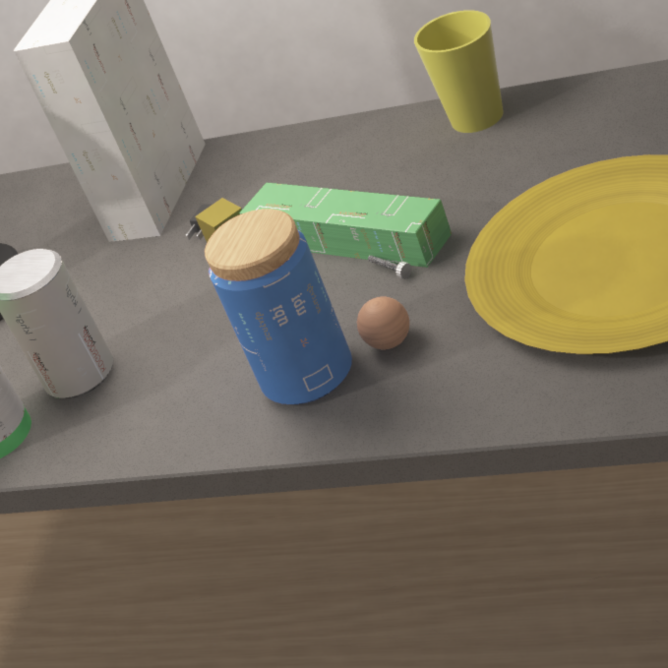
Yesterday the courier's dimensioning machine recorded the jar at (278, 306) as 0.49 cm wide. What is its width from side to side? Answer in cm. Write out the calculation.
0.49 cm can't be right, so I'll go by the picture.
Depth ≈ 108.4 cm
Endpoints: (232, 325), (325, 288)
Size in pixels = √((325 - 232)² + (325 - 288)²) = 100 px
Focal length ≈ 1410 px
Real size = depth · size in pixels / focal length = 108.4 · 100 / 1410 = 7.7 cm
